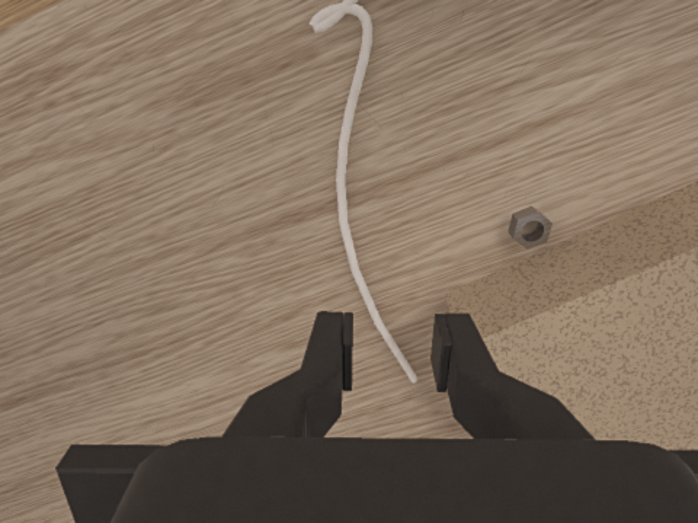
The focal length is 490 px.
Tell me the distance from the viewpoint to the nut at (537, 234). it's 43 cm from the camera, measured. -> Depth: 43 cm.
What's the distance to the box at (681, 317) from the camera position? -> 37.6 cm from the camera.
